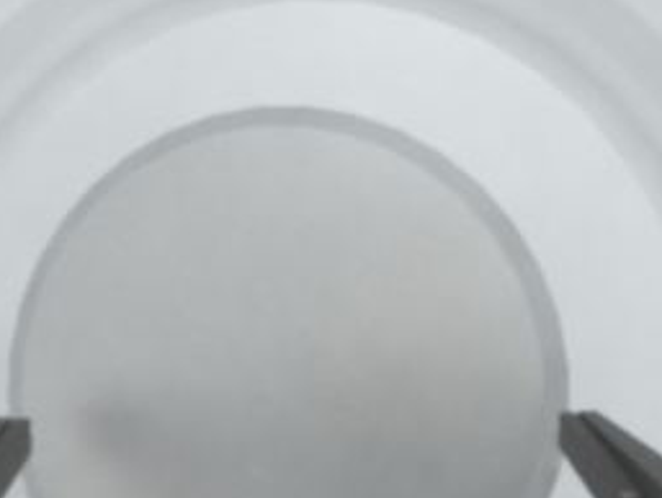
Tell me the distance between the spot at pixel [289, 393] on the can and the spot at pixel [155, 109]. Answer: approx. 6.9 centimeters
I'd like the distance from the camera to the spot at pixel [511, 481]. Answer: approx. 13.3 centimeters
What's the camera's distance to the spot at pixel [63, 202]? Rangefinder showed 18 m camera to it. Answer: Roughly 17.9 centimeters. The 18 m figure must have the wrong number or unit.
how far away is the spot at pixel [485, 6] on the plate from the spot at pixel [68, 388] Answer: approx. 9.9 centimeters
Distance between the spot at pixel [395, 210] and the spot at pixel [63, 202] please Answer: approx. 7.3 centimeters
